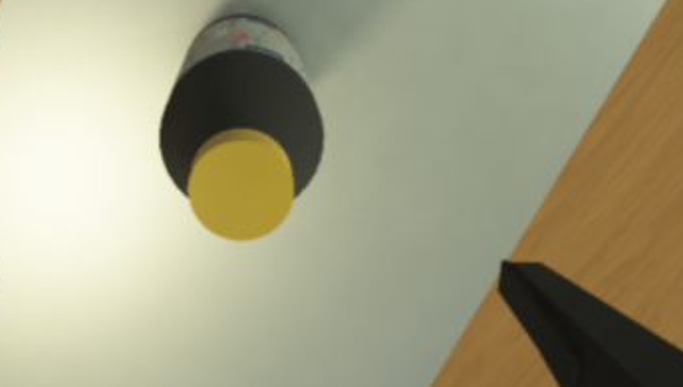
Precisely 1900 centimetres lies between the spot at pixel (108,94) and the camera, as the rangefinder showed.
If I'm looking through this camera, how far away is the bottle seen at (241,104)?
24 centimetres.

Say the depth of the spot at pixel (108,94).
Roughly 37.8 centimetres. The 1900 centimetres figure must have the wrong number or unit.

